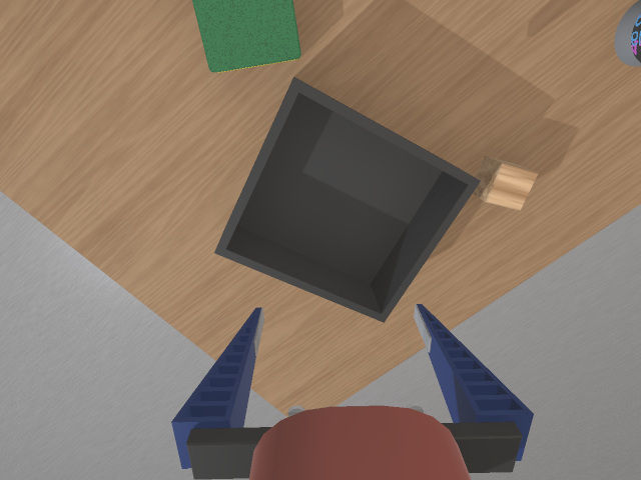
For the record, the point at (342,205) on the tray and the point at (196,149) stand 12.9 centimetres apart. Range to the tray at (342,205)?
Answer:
33.6 centimetres
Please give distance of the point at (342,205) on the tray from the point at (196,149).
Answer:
12.9 centimetres
